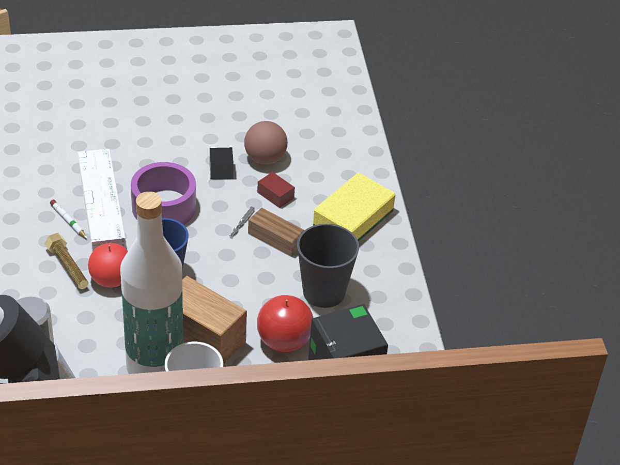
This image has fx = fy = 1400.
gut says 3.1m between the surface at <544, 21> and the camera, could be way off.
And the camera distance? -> approximately 3.83m
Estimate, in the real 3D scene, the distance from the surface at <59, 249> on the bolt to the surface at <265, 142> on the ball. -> approximately 0.35m
